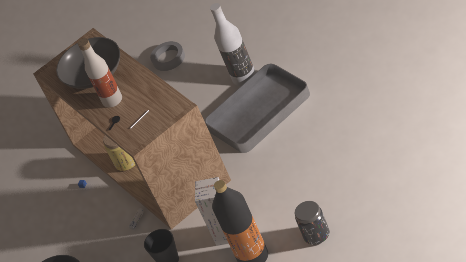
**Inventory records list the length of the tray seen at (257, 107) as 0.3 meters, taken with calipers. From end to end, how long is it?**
0.3 meters end to end.

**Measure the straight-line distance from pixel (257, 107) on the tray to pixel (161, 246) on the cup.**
0.6 meters

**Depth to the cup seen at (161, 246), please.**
The depth is 4.4 meters.

